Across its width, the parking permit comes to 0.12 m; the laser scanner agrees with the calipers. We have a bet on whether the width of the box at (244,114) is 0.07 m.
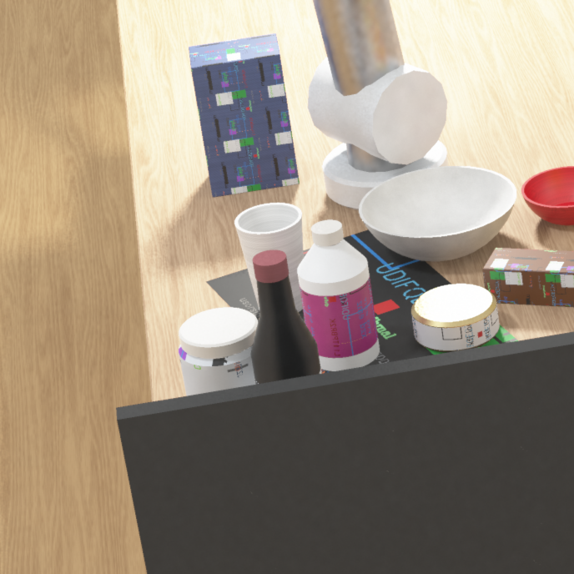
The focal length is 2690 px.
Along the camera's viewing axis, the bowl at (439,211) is 2.9 m out.
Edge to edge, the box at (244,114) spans 0.1 m.
